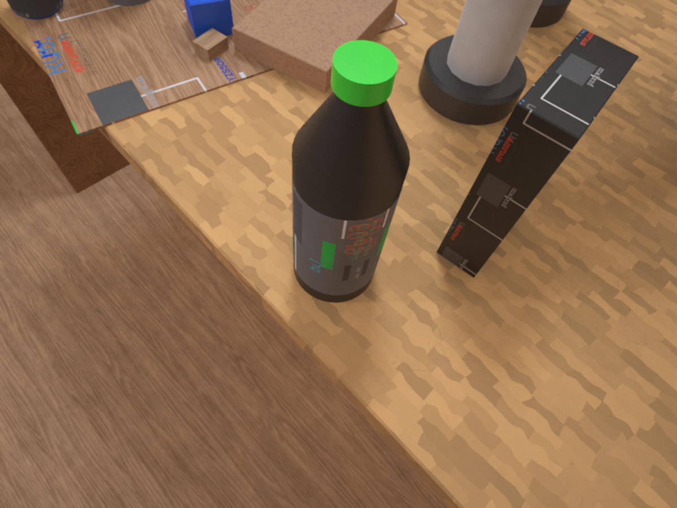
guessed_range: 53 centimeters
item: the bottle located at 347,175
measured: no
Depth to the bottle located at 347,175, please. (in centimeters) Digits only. 23.9
